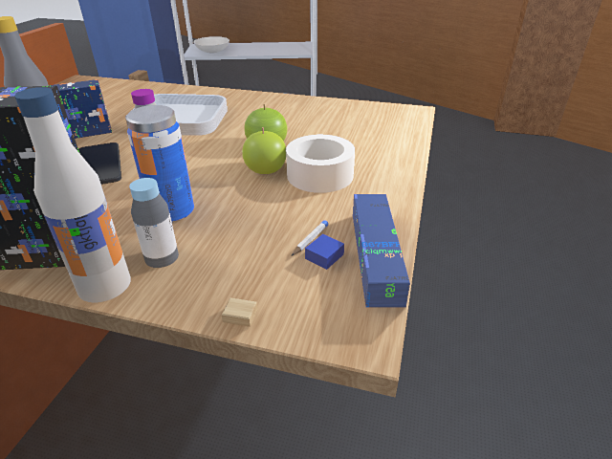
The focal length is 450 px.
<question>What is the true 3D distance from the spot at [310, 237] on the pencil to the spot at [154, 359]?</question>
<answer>Approximately 102.2 cm.</answer>
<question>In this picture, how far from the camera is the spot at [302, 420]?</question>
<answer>Approximately 123.7 cm.</answer>
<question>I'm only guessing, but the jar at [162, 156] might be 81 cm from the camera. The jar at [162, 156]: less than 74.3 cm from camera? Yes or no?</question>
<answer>Yes.</answer>
